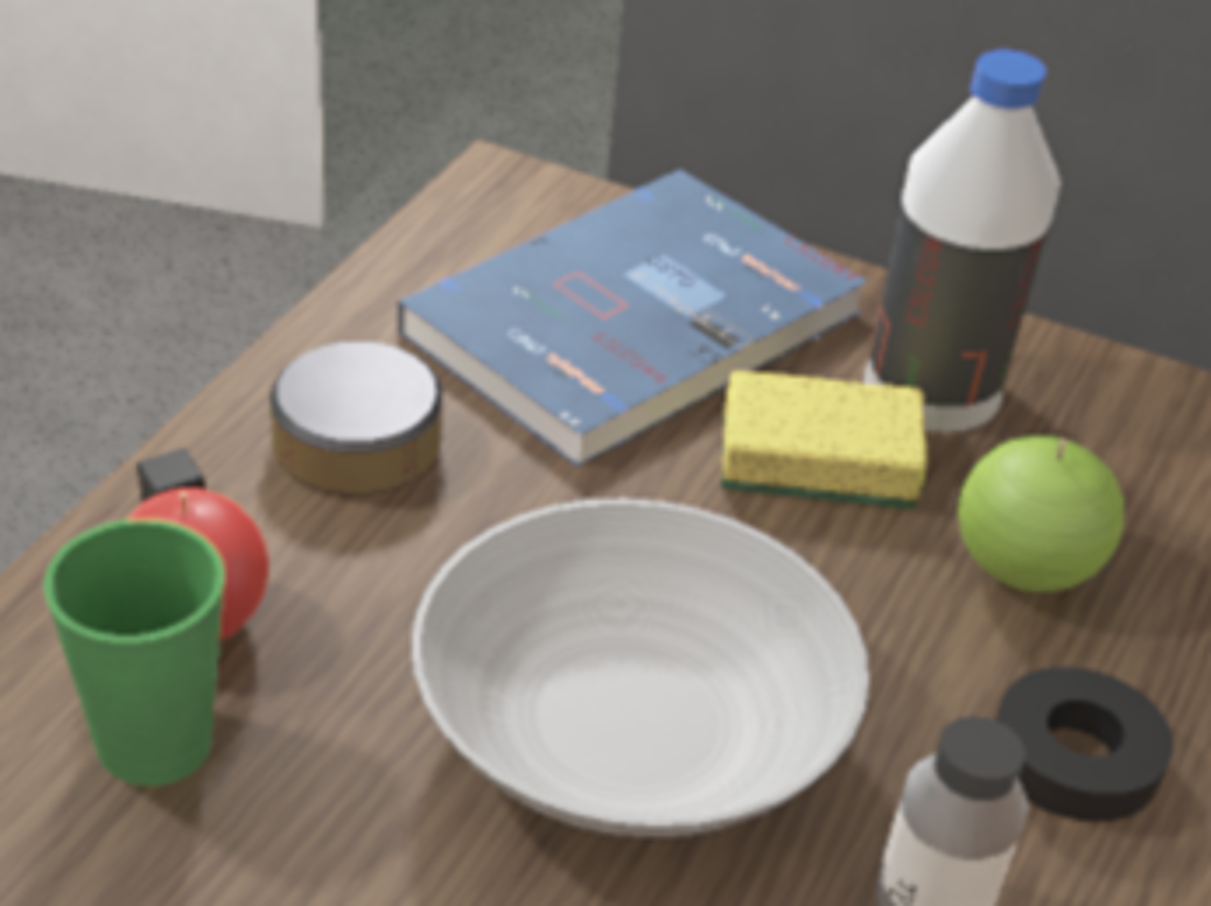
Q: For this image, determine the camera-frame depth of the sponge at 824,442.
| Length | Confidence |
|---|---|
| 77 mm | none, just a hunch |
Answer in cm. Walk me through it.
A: Real span ≈ 9.3 cm
Edges: (727, 431), (922, 450)
Apparent span = √((922 - 727)² + (450 - 431)²) = 196 px
Focal length ≈ 1940 px
Distance from the camera = focal length × real span / apparent span = 1940 × 9.3 / 196 = 92.1 cm
